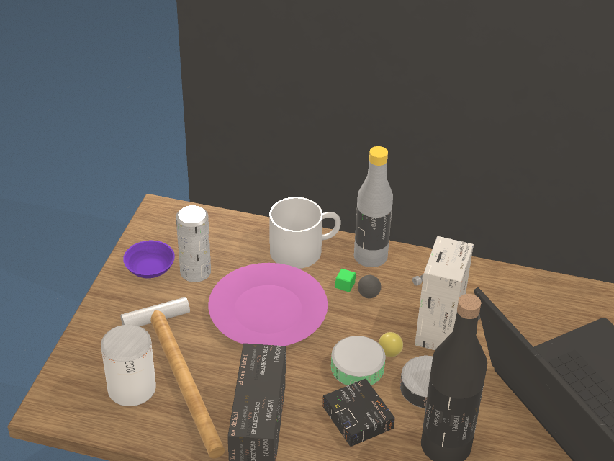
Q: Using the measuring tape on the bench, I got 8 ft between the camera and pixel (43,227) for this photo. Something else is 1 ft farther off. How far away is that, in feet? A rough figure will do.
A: 9 ft.
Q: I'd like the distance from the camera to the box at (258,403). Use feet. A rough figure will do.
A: 4 ft.
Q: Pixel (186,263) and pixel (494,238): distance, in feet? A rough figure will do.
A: 2 ft.
